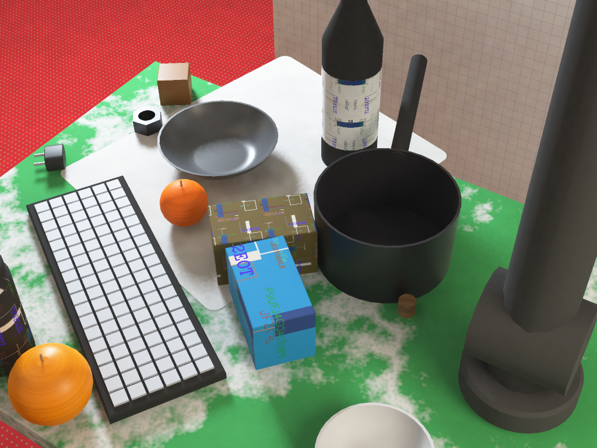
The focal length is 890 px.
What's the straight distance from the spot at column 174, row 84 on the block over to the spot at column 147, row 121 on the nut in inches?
2.9 in
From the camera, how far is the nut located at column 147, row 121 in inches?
49.3 in
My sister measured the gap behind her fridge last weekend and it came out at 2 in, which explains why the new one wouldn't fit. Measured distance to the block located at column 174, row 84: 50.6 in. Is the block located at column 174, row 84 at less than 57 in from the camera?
Yes
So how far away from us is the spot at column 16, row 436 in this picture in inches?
67 in
